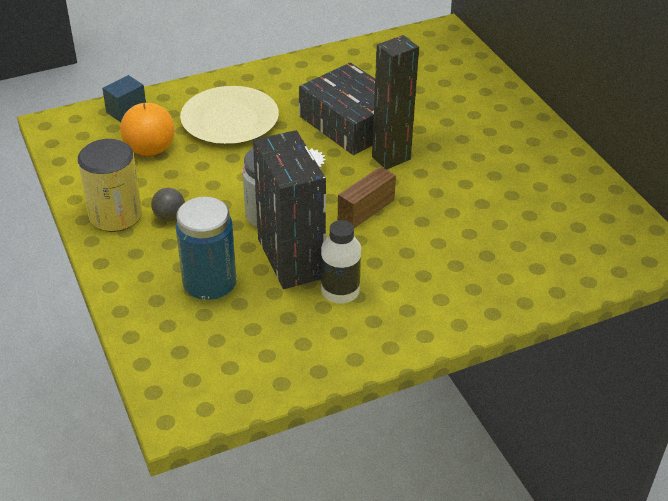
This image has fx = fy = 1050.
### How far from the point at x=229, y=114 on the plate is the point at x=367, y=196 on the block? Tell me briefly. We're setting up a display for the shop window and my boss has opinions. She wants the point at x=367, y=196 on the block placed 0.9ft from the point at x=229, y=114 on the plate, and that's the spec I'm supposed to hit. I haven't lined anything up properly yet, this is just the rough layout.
The distance is about 1.1ft.

